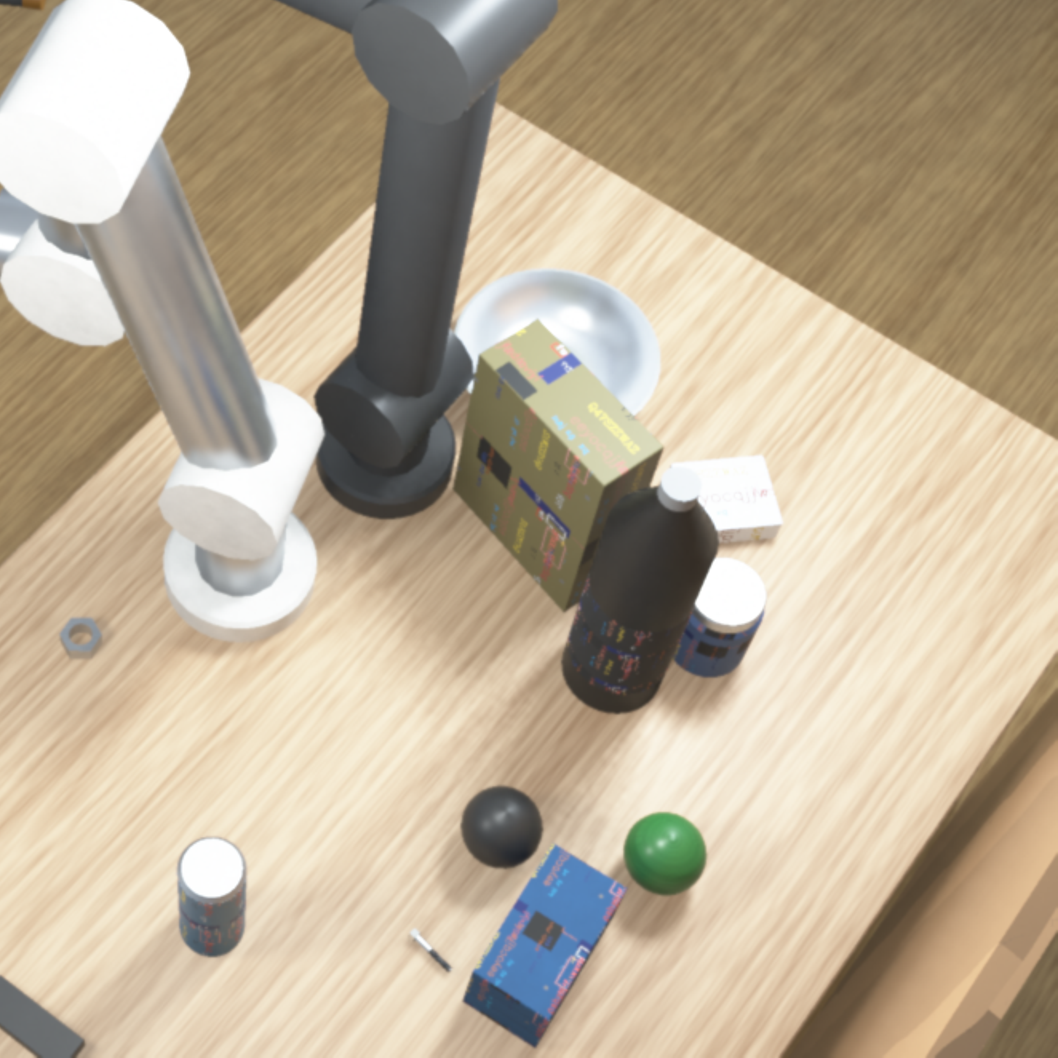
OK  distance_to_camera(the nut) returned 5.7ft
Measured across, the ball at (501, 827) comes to 0.2ft.
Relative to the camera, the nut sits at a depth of 5.7ft.
